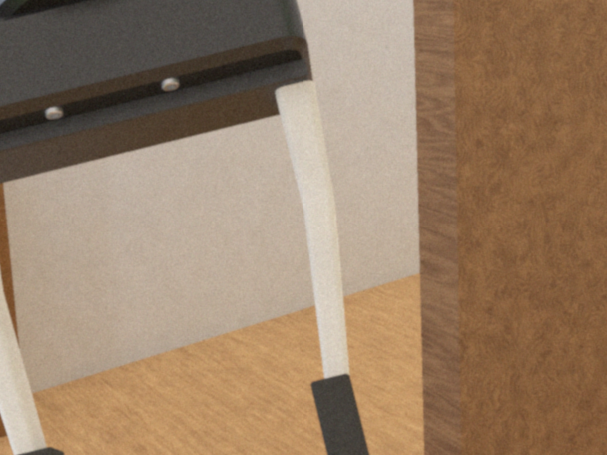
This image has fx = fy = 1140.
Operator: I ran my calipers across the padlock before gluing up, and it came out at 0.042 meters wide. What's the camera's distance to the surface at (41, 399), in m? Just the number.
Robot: 3.457
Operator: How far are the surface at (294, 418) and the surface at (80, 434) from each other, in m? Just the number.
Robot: 0.595
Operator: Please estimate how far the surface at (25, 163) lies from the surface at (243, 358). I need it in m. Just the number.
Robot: 3.432
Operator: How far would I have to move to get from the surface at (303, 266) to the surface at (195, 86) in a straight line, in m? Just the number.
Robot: 3.893
